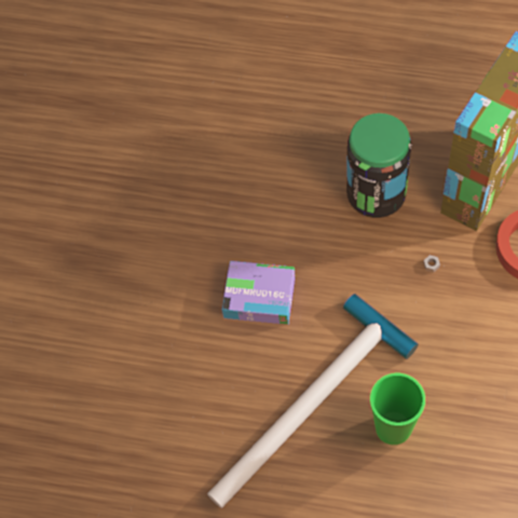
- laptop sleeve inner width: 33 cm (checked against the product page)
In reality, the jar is 8 cm wide.
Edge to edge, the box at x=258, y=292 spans 9 cm.
